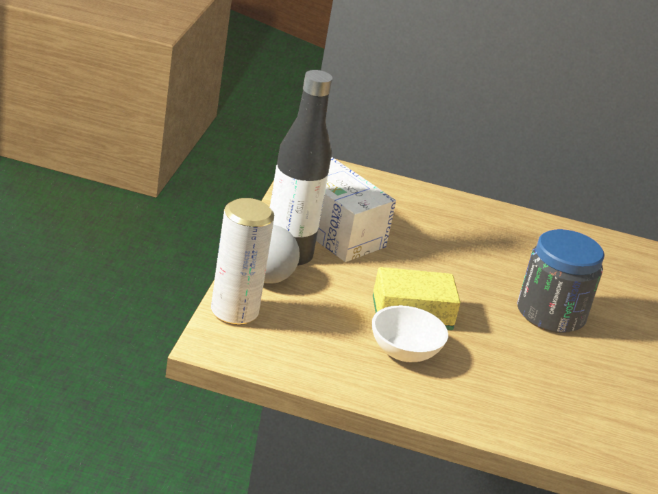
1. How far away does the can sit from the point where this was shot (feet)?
4.7 ft.
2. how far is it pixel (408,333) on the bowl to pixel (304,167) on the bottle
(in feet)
0.7 ft.
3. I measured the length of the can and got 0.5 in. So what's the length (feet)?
It looks closer to 0.5 ft, so I'd double-check that 0.5 in.
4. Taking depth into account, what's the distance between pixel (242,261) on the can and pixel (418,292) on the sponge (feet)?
0.7 ft.
